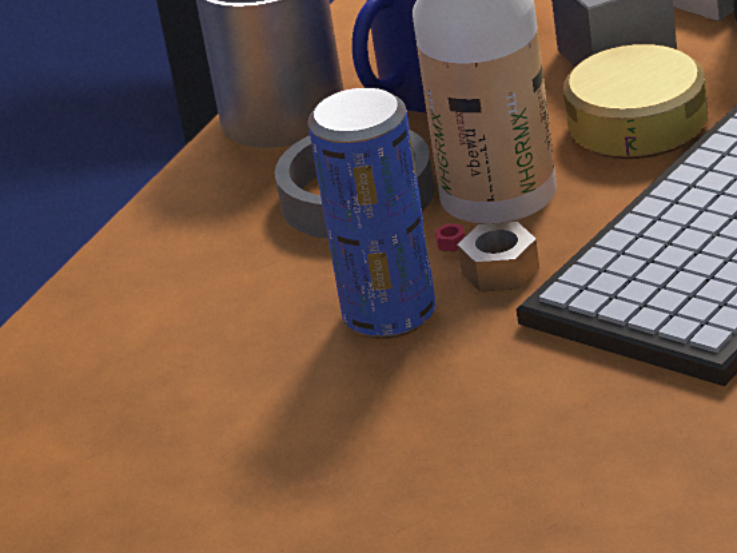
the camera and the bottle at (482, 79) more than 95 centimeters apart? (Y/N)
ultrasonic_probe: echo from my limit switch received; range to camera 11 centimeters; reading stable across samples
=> Y
